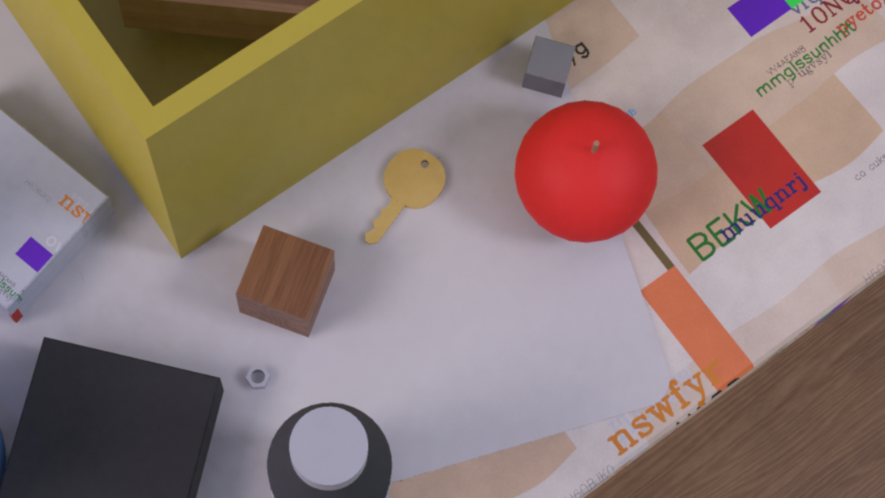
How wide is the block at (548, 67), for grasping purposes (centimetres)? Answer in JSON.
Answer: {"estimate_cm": 1.9}
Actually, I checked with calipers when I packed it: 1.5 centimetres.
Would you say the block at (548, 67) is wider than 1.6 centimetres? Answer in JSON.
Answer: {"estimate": false}
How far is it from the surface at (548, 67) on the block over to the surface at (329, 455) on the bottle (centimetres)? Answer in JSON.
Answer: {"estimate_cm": 19.8}
